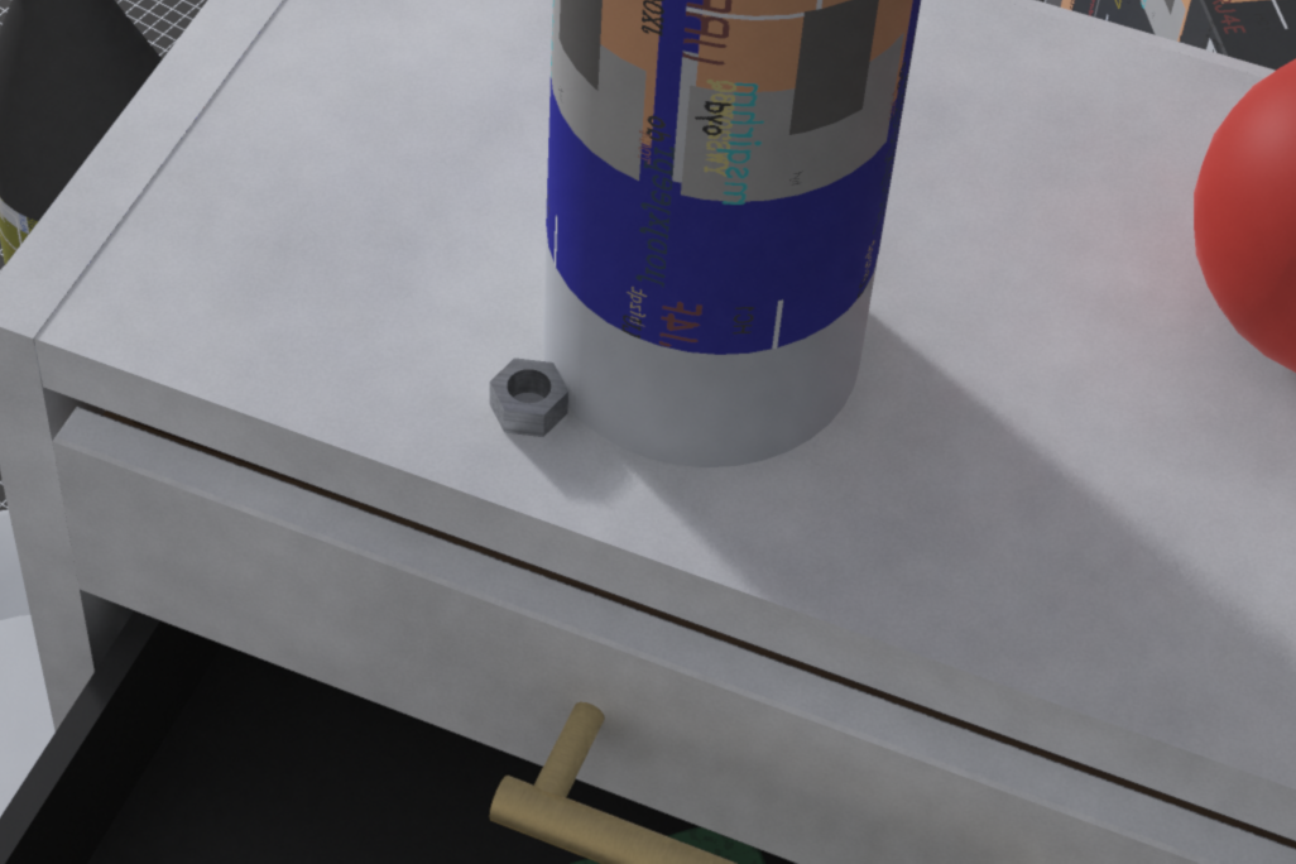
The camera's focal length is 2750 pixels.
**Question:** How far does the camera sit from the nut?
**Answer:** Approximately 25.3 in.

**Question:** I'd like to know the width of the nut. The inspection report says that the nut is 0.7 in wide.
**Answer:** 0.7 in.

